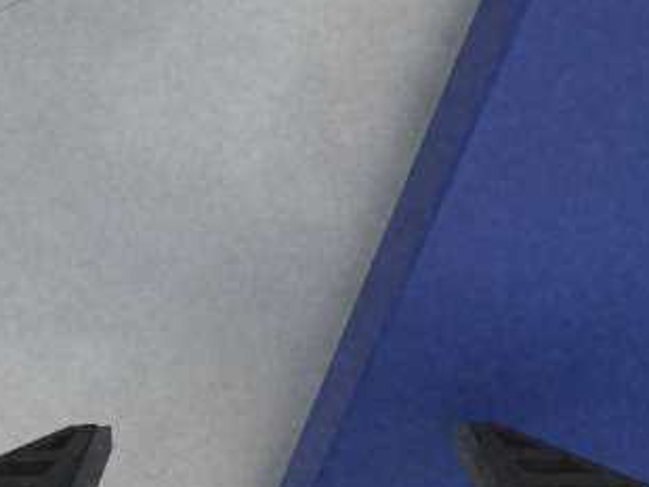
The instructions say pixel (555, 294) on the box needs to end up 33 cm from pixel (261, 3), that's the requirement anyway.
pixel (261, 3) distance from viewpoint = 11 cm
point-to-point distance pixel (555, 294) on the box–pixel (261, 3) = 6 cm
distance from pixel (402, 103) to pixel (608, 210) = 4 cm
